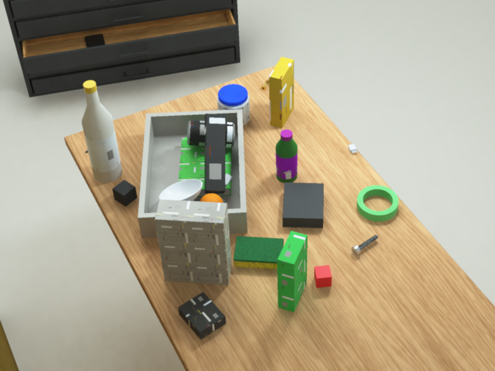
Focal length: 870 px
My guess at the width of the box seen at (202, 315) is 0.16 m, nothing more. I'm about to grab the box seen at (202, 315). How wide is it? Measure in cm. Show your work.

Distance from the camera ≈ 193.2 cm
Edges: (189, 300), (215, 330)
Size in pixels = √((215 − 189)² + (330 − 300)²) = 40 px
Actual size = distance from the camera × size in pixels ÷ focal length = 193.2 × 40 ÷ 870 = 8.9 cm
